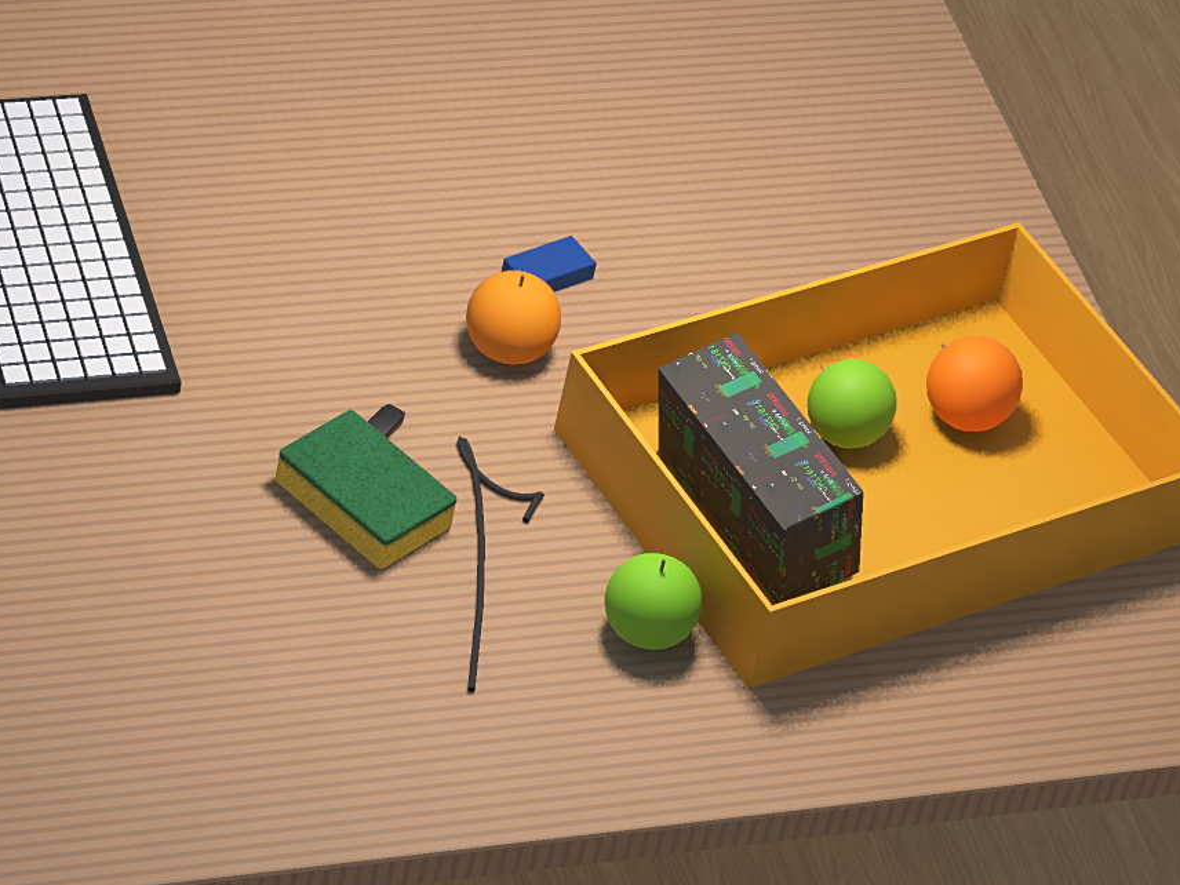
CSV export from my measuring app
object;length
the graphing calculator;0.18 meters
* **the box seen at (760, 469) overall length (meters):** 0.19
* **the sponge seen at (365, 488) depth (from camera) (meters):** 3.22
